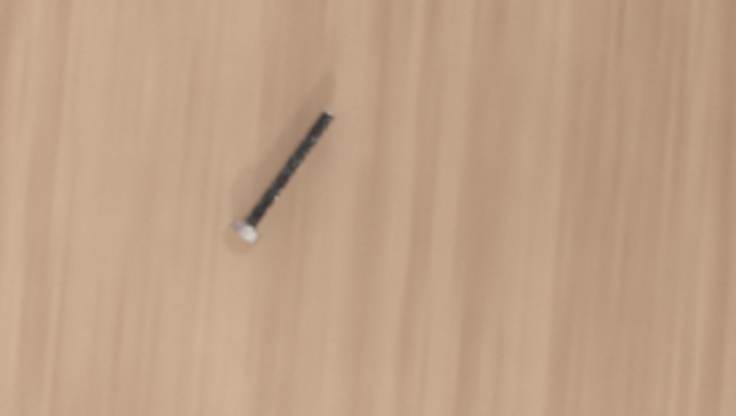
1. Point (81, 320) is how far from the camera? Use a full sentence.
Point (81, 320) is at a depth of 19.6 centimeters.
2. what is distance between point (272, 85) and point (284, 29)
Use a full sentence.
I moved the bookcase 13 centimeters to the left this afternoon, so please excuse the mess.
Going straight from point (272, 85) to point (284, 29) covers 1 centimeter.
